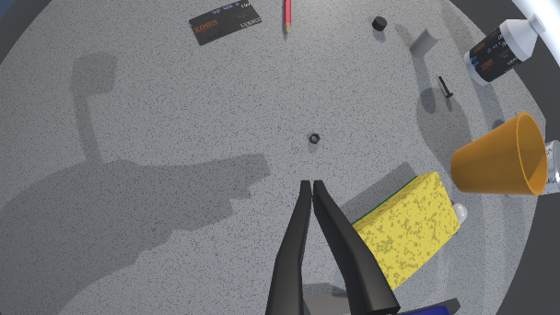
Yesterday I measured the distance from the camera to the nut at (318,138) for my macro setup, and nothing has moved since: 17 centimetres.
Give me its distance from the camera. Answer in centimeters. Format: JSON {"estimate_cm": 17}
